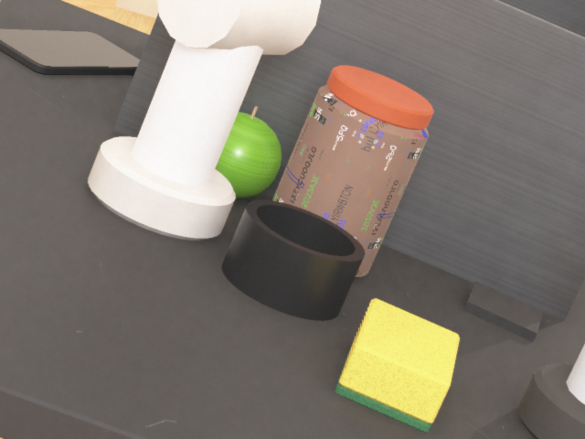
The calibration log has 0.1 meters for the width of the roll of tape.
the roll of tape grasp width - 0.1 meters.
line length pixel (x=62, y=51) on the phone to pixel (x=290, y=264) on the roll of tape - 0.5 meters.
